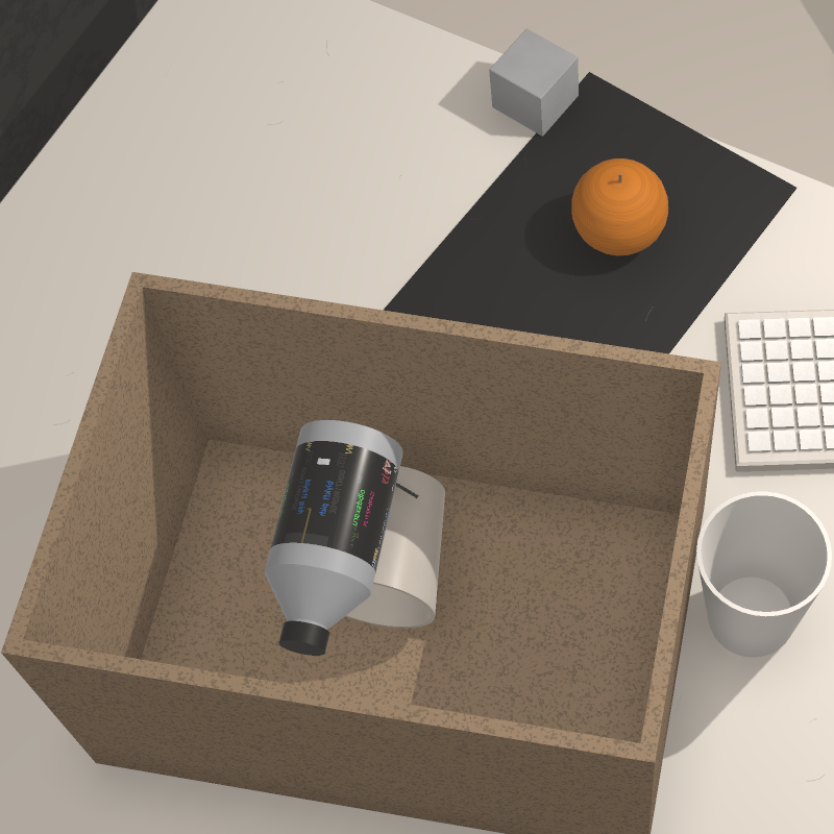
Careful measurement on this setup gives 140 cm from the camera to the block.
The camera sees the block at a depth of 140 cm.
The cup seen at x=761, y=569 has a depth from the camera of 125.5 cm.
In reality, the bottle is 6.6 cm wide.
